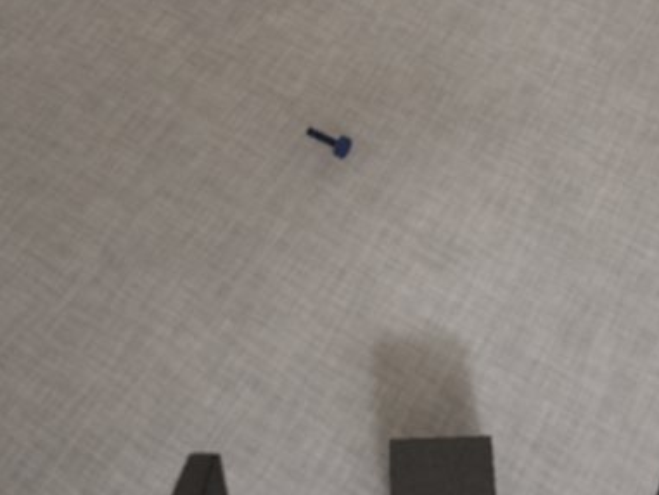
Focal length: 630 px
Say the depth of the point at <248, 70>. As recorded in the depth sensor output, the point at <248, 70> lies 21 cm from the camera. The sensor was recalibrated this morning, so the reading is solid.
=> Seen from the camera, the point at <248, 70> lies at a depth of 21 cm.
